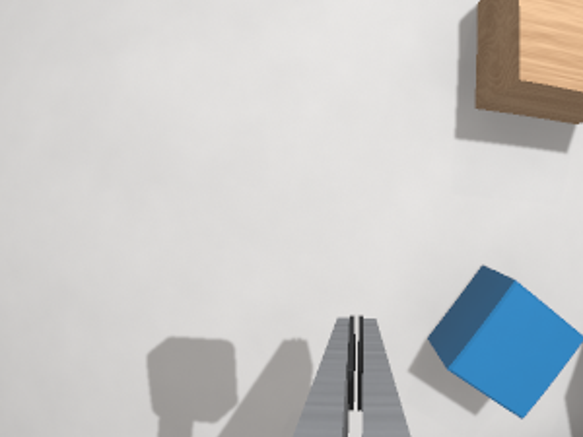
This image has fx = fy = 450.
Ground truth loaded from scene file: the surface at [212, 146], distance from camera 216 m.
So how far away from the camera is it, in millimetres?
216 m can't be right. It looks like about 216 mm.
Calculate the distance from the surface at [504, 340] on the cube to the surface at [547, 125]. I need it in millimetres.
Roughly 114 mm.
